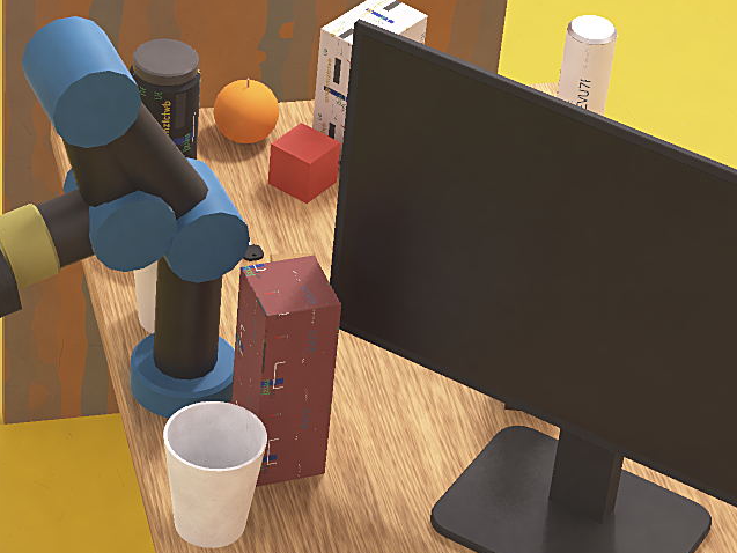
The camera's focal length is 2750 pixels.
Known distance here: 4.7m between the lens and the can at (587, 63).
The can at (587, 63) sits 4.7m from the camera.
